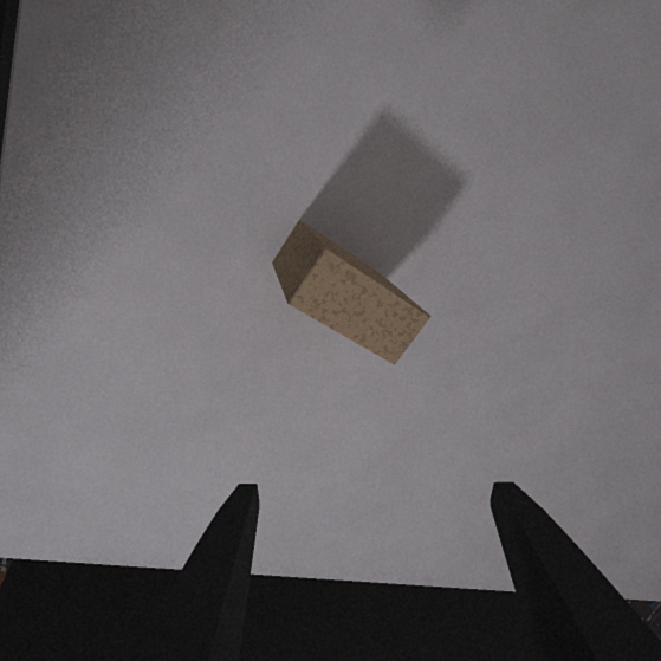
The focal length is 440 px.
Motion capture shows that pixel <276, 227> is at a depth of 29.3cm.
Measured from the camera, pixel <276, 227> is 29.3cm away.
